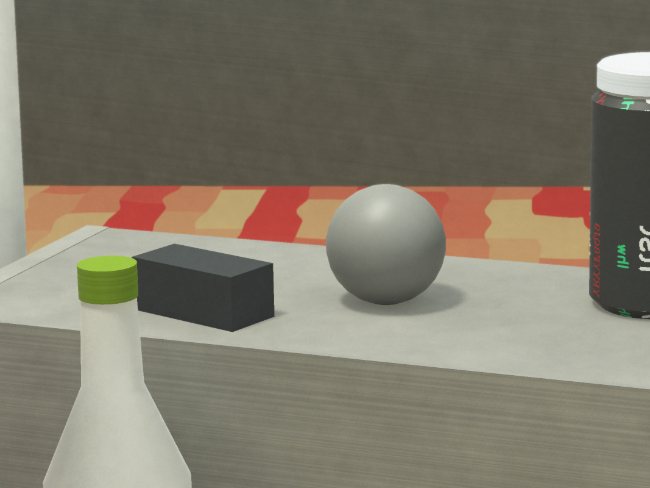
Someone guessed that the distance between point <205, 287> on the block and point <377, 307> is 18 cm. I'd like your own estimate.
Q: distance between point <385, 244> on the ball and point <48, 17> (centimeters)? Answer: Around 424 cm, point to point.
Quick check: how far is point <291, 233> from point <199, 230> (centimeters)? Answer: My estimate is 11 cm.
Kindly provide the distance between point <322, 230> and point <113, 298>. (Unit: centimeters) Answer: Around 129 cm, point to point.
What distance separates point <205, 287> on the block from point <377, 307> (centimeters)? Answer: Close to 10 cm.
